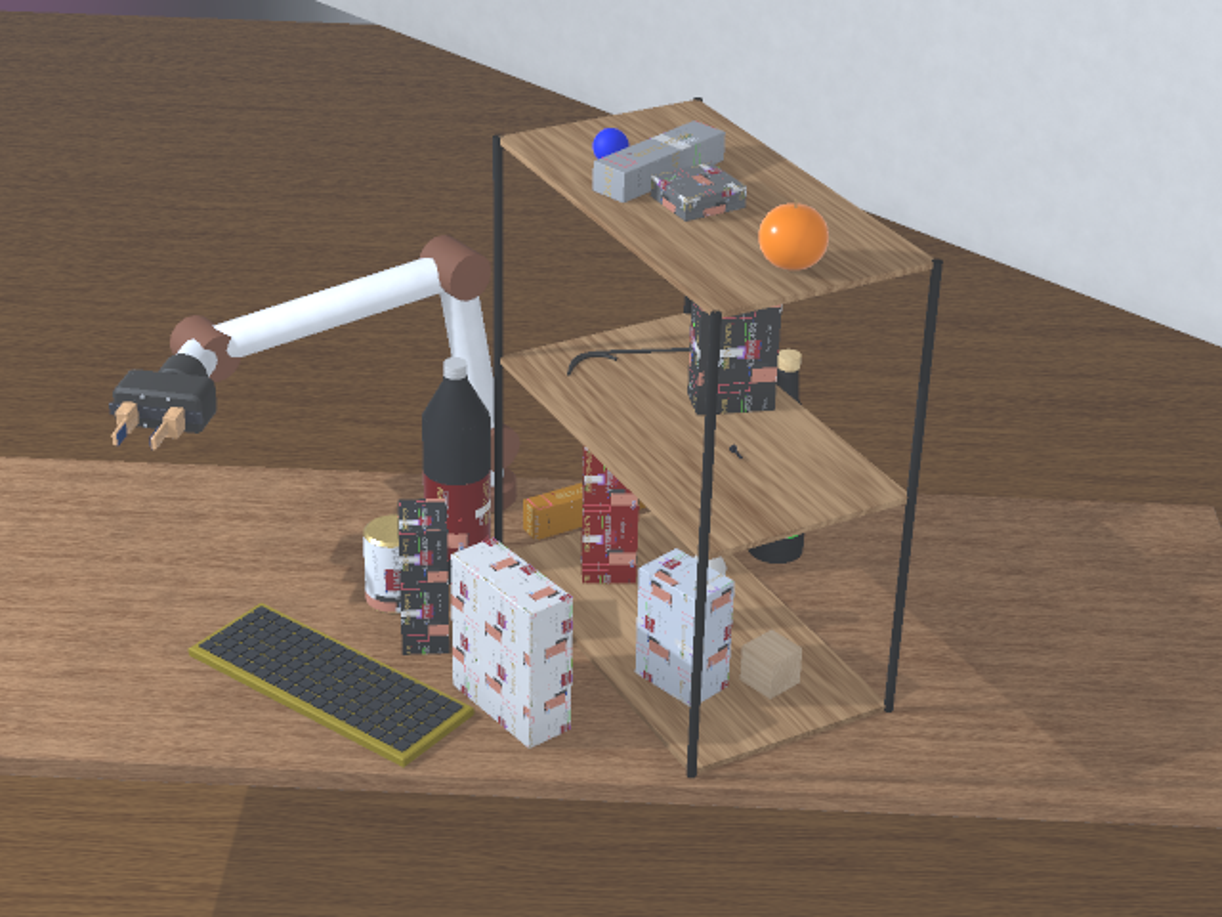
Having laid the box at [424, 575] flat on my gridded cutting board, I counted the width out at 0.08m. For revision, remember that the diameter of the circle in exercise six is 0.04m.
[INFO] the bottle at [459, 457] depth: 3.89m
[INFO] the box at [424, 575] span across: 0.08m
